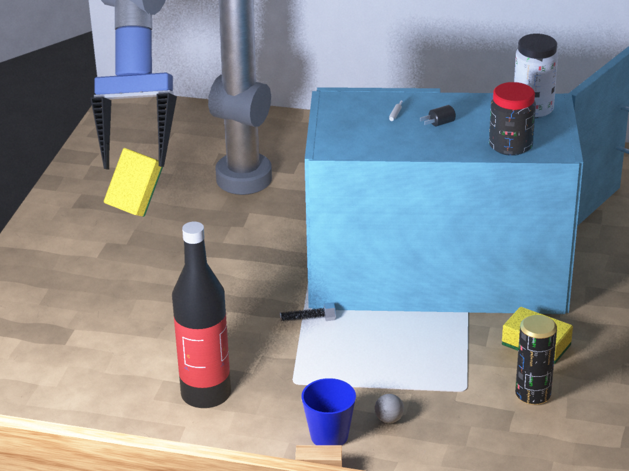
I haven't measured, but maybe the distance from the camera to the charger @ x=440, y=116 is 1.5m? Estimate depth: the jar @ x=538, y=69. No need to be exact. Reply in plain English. Roughly 2.3m from the viewpoint.
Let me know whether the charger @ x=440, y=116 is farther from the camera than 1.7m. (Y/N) Y
